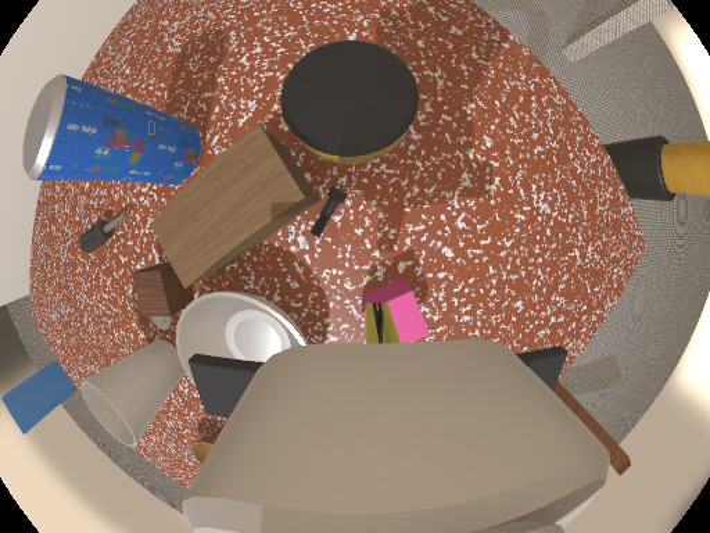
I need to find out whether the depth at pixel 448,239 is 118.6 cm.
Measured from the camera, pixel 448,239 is 17.9 cm away.
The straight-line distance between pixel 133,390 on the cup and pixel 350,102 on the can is 25.6 cm.
